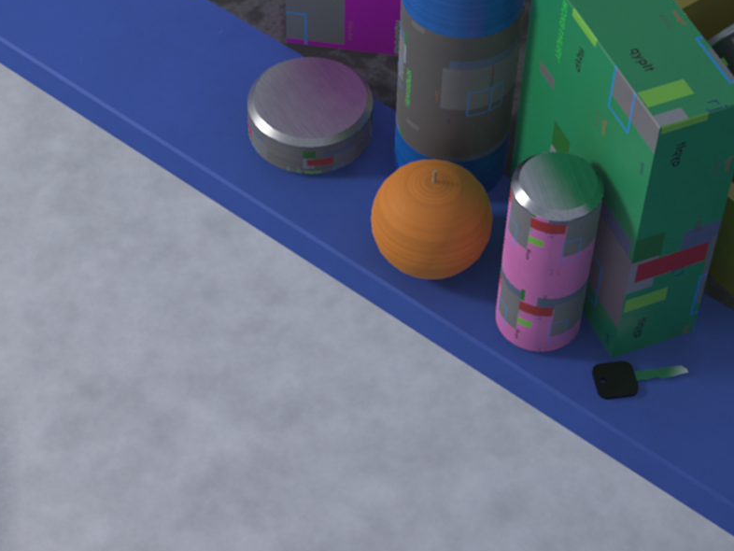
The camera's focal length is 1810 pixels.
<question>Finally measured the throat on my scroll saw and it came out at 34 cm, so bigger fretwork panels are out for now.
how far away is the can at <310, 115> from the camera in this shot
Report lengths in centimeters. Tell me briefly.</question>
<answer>Roughly 121 cm from the viewpoint.</answer>
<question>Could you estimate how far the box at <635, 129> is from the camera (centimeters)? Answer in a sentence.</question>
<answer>The camera is 99.8 cm from the box at <635, 129>.</answer>
